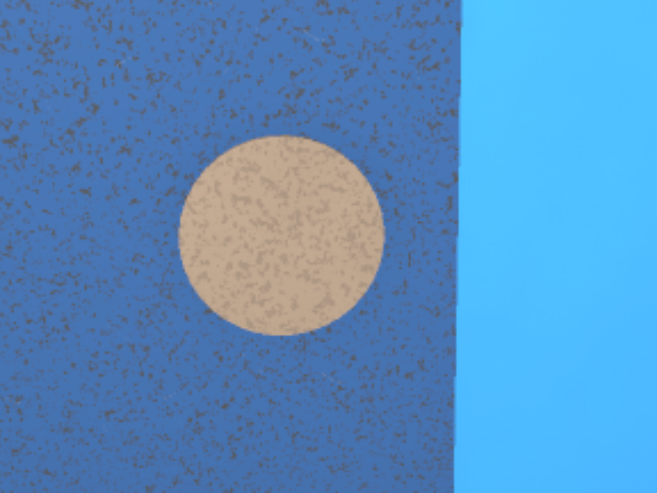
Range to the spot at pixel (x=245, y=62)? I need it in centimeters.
33.5 cm.
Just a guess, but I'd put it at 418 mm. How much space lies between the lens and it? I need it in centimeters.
33.5 cm.
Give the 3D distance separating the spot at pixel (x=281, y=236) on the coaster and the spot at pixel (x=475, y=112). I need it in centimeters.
9.7 cm.
